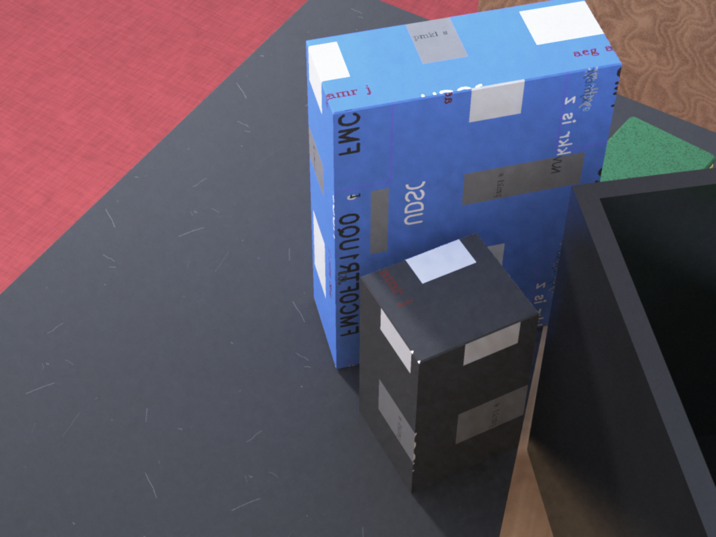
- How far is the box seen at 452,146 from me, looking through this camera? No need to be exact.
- 73 centimeters
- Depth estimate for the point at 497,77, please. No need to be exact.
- 71 centimeters
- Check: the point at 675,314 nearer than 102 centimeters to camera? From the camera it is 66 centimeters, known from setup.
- yes
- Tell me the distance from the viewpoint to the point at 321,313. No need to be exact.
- 80 centimeters
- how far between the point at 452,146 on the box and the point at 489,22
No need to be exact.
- 6 centimeters
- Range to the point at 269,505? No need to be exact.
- 72 centimeters
